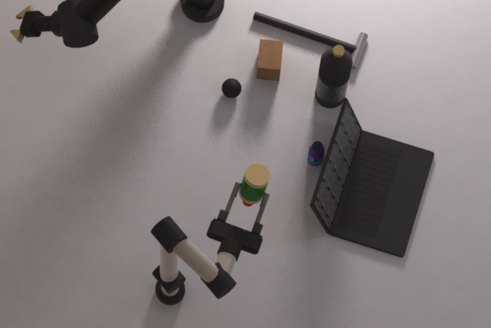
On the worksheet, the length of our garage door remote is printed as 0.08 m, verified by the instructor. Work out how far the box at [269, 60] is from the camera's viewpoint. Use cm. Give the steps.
Physical size ≈ 11.4 cm
Opposite edges: (267, 79), (271, 40)
Size in pixels = √((271 − 267)² + (79 − 40)²) = 39 px
Focal length ≈ 1500 px
Distance = focal length × physical size ÷ size in pixels = 1500 × 11.4 ÷ 39 = 438.5 cm
